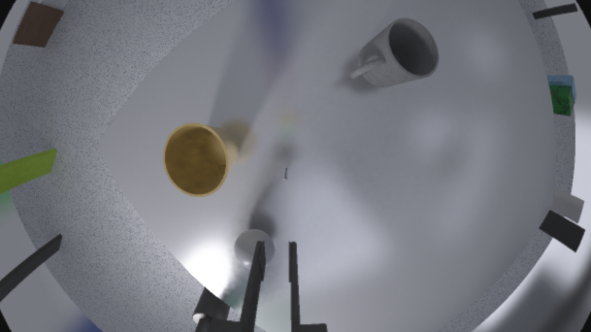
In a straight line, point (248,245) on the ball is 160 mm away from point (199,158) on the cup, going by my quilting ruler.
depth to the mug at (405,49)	260 mm
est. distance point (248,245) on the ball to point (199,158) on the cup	160 mm
